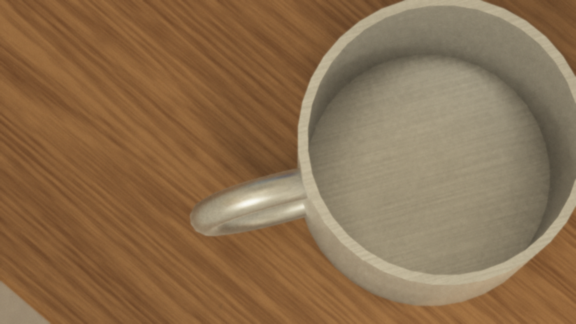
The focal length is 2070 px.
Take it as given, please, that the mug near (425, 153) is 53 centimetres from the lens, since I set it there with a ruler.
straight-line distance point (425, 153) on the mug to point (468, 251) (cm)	3
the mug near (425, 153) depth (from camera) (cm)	53
